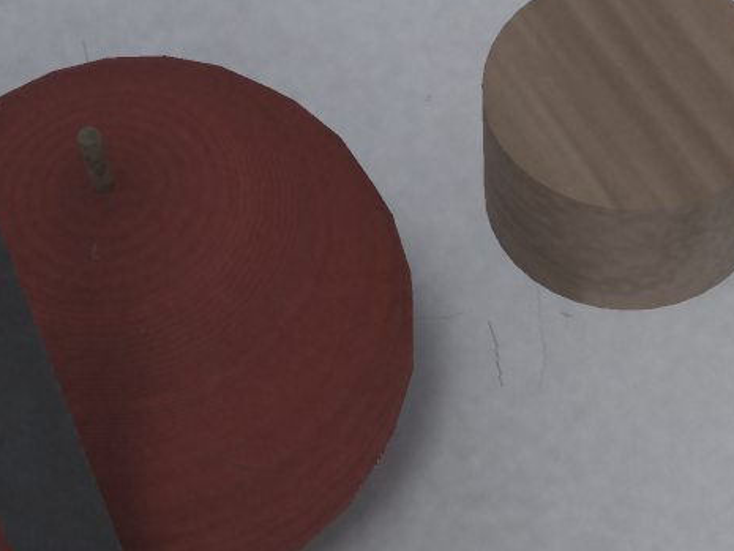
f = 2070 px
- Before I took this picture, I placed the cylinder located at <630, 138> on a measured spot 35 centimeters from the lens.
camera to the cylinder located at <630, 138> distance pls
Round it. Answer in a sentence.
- The z-distance from the camera to the cylinder located at <630, 138> is 35 centimeters.
